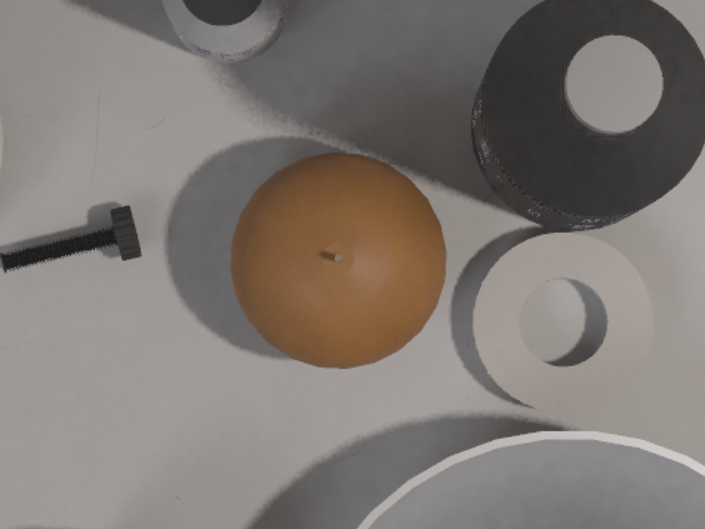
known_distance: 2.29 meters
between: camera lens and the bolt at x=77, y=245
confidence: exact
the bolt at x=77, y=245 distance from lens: 2.29 meters.
